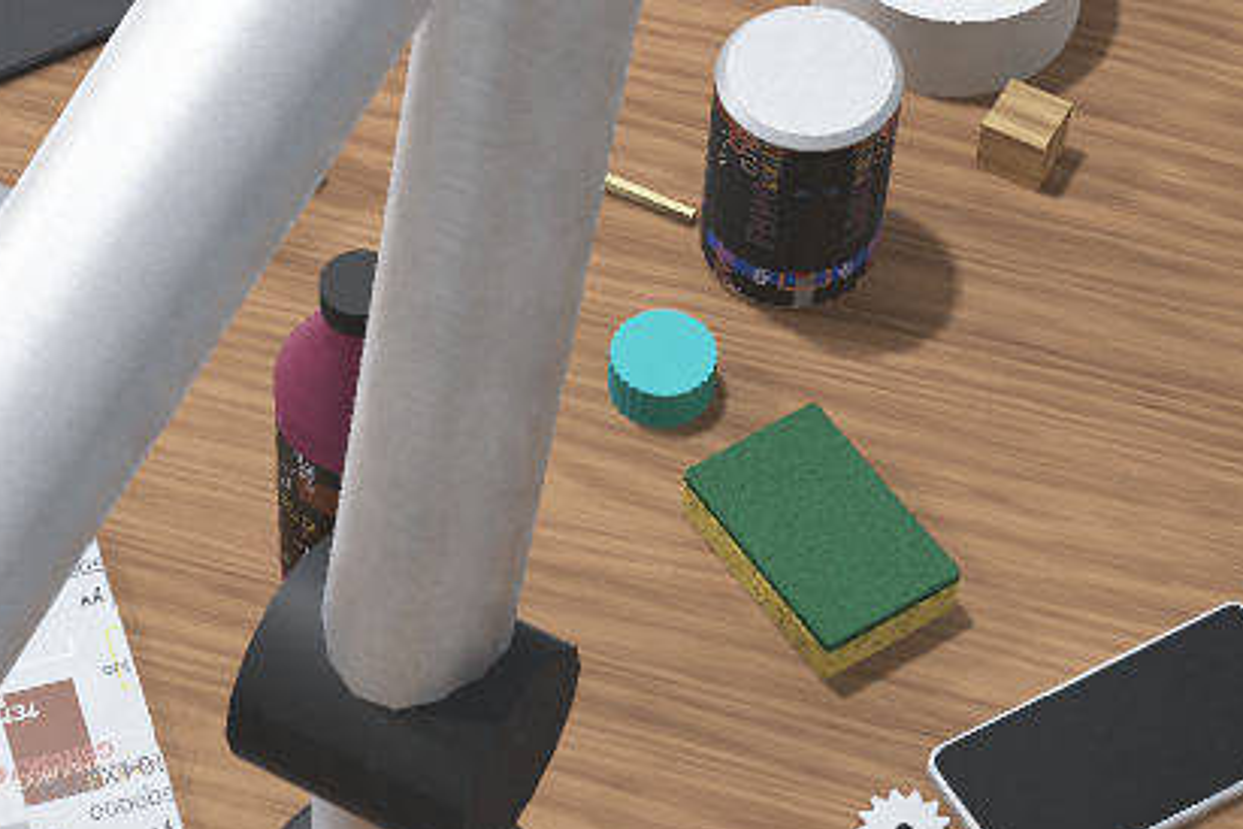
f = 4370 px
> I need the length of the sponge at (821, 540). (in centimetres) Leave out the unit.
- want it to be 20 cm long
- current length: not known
10
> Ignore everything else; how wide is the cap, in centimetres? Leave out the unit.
4
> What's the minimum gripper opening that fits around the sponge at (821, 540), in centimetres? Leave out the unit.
7
